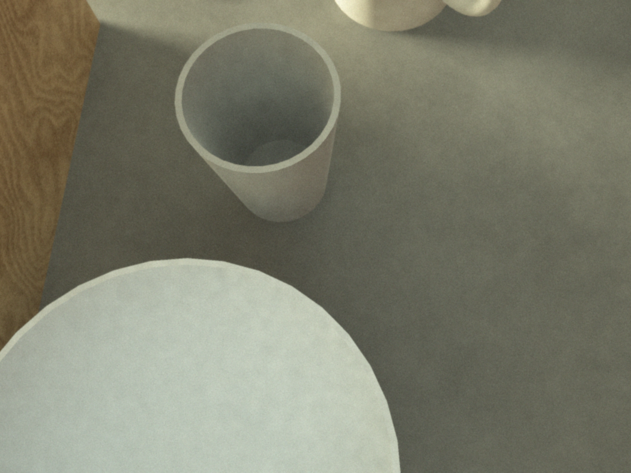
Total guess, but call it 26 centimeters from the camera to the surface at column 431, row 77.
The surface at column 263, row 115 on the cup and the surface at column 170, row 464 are 19 centimeters apart.
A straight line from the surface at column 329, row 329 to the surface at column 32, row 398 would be 15 centimeters long.
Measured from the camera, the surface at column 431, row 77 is 44 centimeters away.
